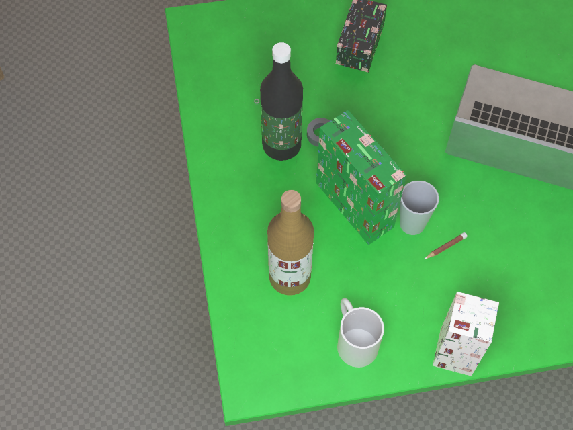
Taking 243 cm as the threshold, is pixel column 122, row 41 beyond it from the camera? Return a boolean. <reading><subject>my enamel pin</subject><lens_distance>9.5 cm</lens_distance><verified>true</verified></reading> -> True
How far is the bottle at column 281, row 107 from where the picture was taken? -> 165 cm
